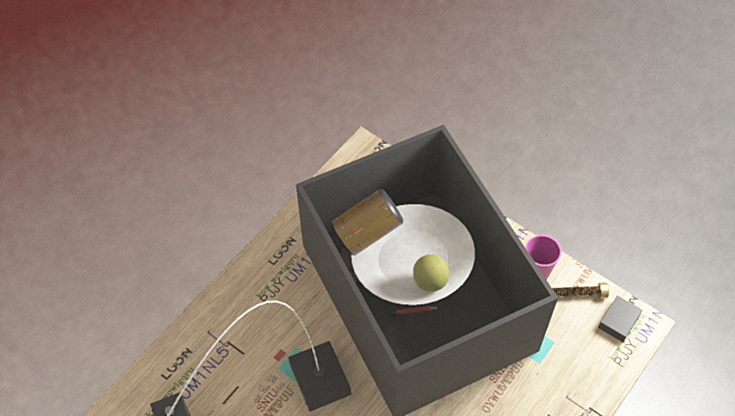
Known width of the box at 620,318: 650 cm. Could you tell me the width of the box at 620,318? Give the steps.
650 cm can't be right, so I'll go by the picture.
Depth ≈ 183.1 cm
Edges: (606, 310), (633, 326)
Size in the image = sqrt((633 - 606)^2 + (326 - 310)^2) = 31 px
Focal length ≈ 990 px
Real size = depth * size in the image / focal length = 183.1 * 31 / 990 = 5.7 cm
